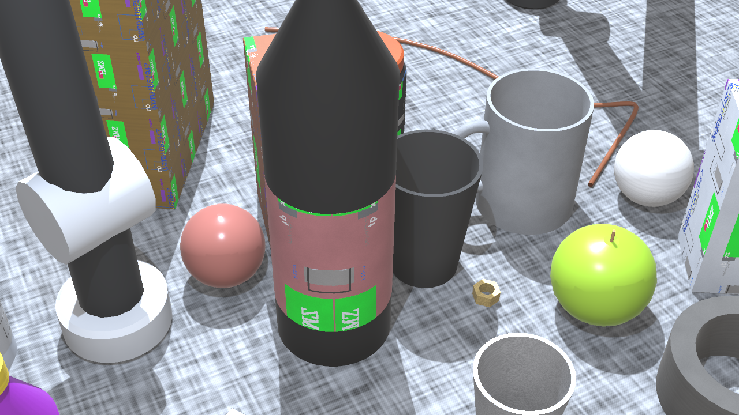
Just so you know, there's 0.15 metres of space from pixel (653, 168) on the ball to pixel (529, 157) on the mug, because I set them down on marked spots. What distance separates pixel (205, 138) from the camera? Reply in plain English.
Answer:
In camera coordinates, pixel (205, 138) has a depth of 1.165 metres.
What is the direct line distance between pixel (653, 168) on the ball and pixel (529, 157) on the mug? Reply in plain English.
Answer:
Straight-line distance, pixel (653, 168) on the ball to pixel (529, 157) on the mug: 0.15 metres.
